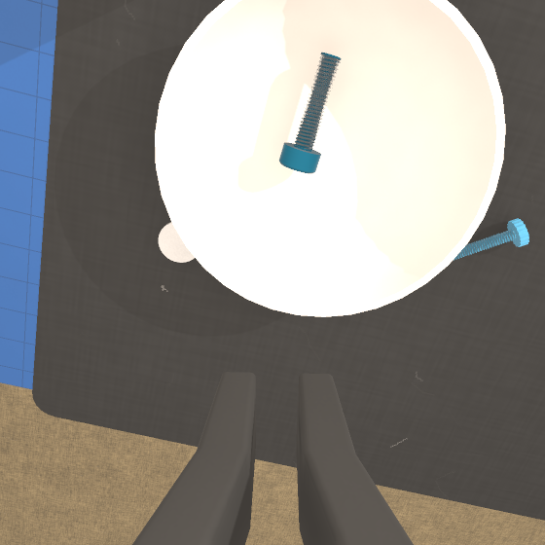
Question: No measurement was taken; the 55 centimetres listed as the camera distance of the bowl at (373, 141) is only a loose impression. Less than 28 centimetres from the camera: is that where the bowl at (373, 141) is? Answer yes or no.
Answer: yes

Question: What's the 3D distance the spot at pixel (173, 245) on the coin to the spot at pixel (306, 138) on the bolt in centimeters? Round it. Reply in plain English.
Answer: Just about 8 centimetres.

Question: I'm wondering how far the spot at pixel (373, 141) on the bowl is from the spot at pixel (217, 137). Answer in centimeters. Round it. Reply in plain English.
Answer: Looks like 6 centimetres.

